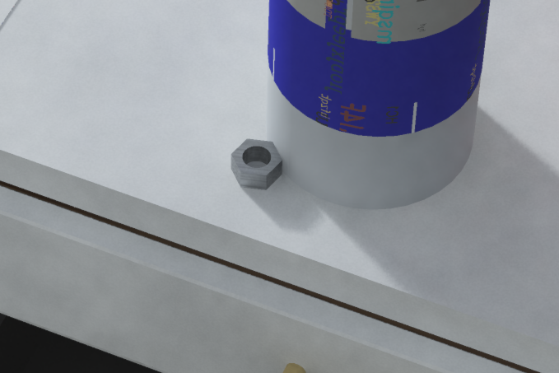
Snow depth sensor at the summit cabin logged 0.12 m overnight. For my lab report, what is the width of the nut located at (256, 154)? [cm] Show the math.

Depth ≈ 98.1 cm
Edges: (231, 161), (282, 167)
Span in pixels = √((282 − 231)² + (167 − 161)²) = 51 px
Focal length ≈ 2750 px
True span = depth × span in pixels / focal length = 98.1 × 51 / 2750 = 1.8 cm
